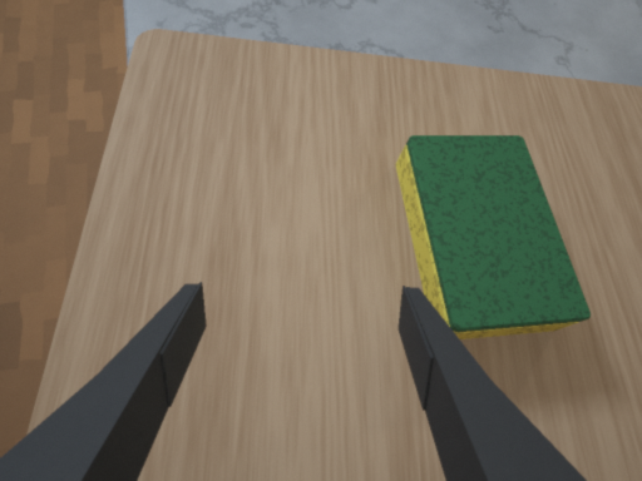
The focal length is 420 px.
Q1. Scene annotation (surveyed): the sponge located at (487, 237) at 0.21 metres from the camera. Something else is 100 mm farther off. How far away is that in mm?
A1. 310

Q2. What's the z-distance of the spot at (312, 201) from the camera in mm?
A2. 236

